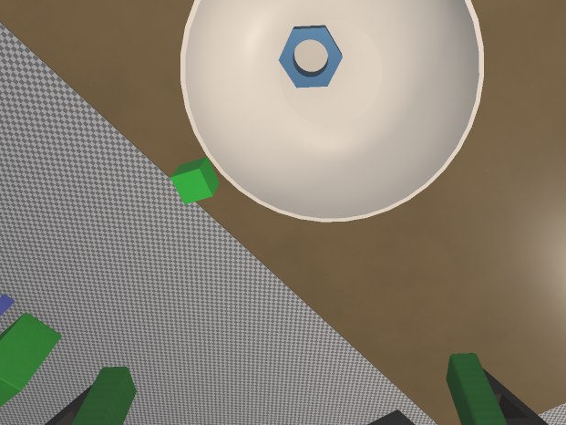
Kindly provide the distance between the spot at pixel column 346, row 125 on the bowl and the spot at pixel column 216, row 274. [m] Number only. 1.329
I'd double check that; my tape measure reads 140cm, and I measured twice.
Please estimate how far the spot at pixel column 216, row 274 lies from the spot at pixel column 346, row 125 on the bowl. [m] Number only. 1.4
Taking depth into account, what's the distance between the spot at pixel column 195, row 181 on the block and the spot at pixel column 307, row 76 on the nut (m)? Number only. 0.127
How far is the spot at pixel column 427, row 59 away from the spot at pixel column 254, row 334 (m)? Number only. 1.656
